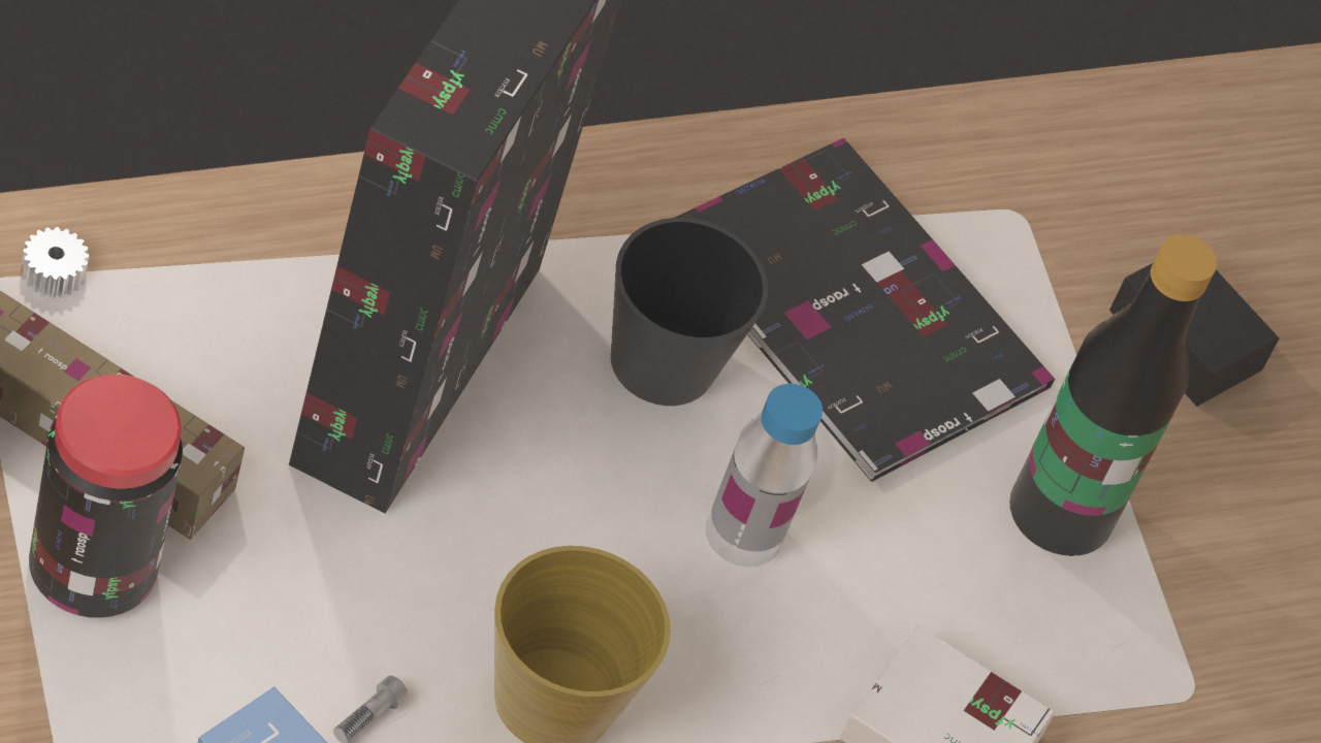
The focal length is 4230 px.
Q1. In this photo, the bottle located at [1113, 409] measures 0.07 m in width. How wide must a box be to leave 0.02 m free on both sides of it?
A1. 0.11 m

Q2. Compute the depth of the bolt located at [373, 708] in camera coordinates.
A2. 2.58 m

